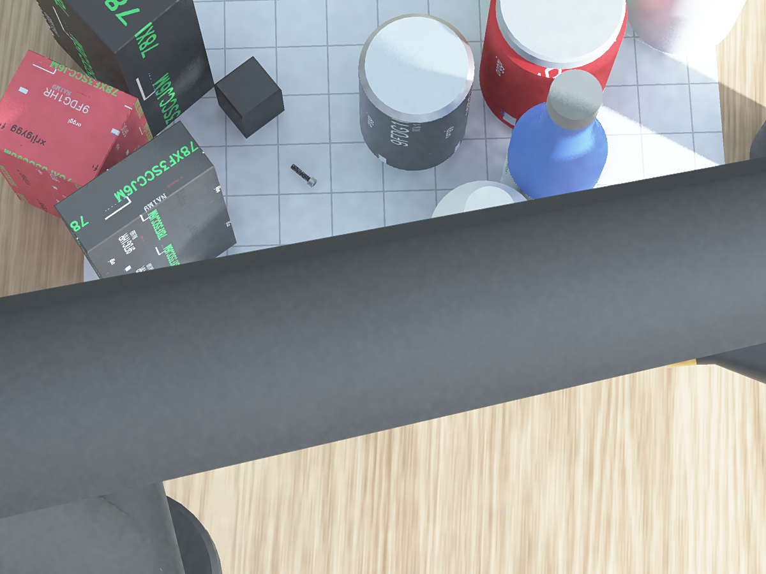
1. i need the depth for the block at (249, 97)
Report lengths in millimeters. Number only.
1177
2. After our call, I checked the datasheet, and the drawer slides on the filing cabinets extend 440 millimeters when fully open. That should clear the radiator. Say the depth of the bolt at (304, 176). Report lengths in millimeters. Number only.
1204
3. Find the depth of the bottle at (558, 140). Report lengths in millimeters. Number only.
1014
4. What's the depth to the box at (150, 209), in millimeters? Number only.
1023
